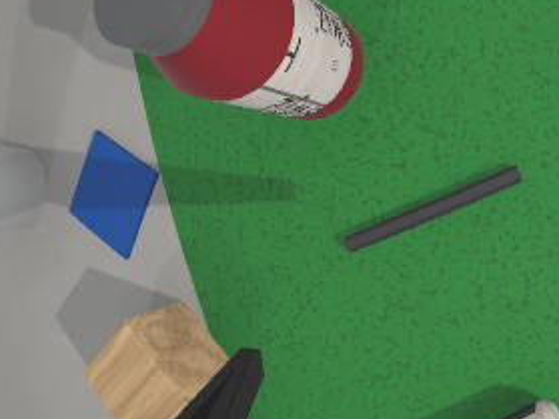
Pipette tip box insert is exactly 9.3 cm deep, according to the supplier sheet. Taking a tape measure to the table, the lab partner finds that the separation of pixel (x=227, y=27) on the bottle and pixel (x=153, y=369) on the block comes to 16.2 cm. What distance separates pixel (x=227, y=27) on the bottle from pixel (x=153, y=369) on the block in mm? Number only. 162
